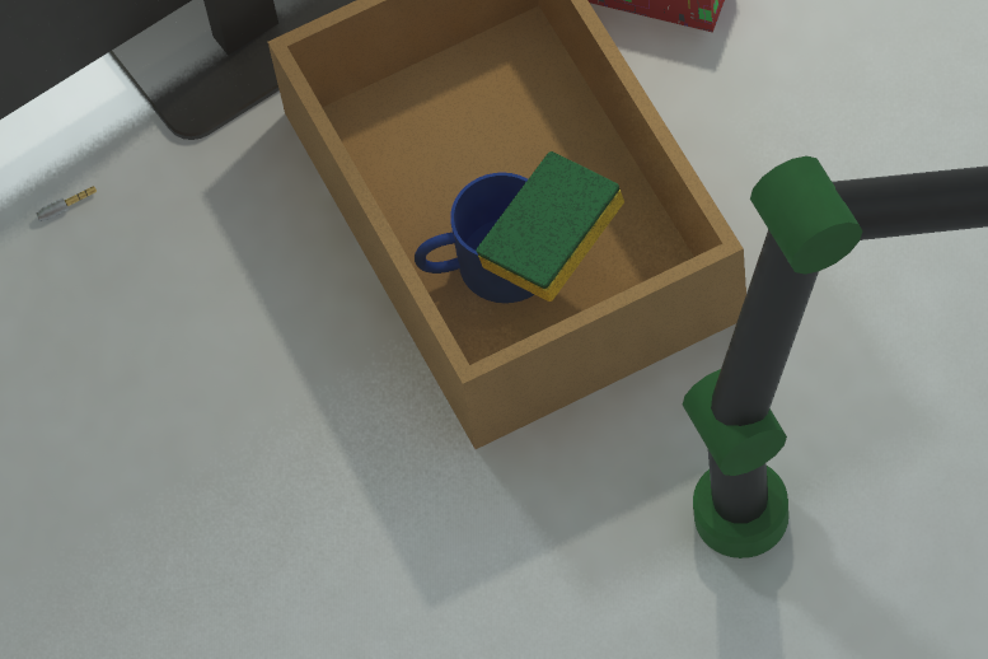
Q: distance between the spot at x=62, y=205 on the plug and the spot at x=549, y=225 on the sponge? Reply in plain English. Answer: 1.5 ft
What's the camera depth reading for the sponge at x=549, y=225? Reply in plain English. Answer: That's 11.6 ft.
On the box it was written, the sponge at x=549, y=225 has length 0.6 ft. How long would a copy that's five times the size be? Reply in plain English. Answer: It works out to 3 ft.
